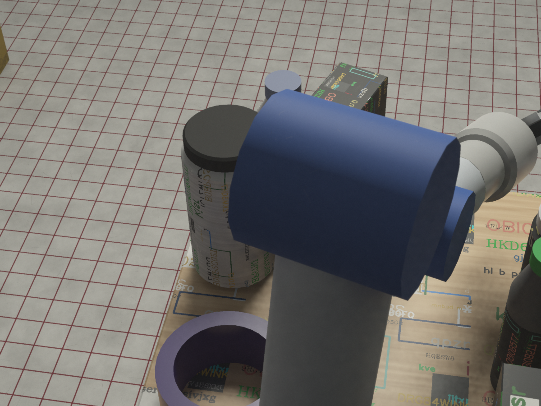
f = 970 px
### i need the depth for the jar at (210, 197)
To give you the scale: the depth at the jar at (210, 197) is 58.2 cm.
58.2 cm

